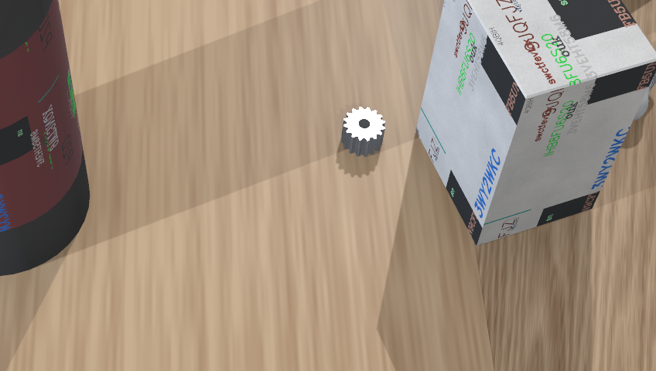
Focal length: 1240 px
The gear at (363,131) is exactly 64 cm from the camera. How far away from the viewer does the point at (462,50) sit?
approx. 57 cm
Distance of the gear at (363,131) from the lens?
64 cm
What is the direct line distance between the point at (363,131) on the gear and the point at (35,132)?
approx. 18.4 cm
